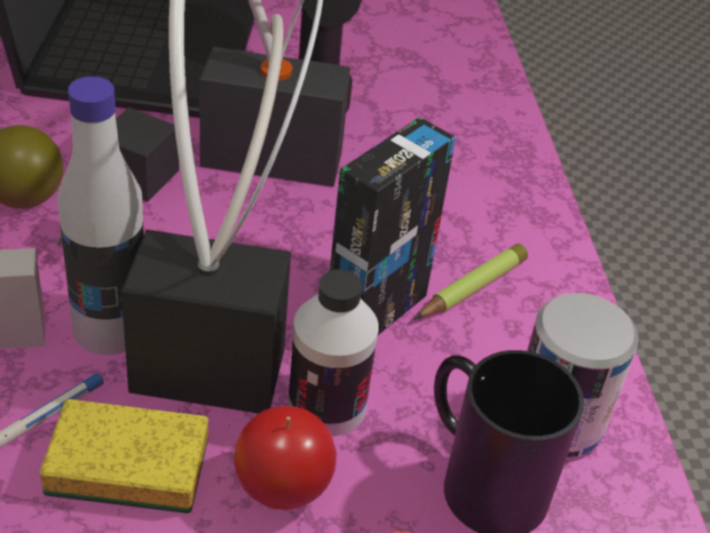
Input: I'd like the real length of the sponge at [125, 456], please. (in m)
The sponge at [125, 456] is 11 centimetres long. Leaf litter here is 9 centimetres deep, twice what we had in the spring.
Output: 0.11 metres
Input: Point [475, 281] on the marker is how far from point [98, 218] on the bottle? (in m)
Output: 0.344 metres
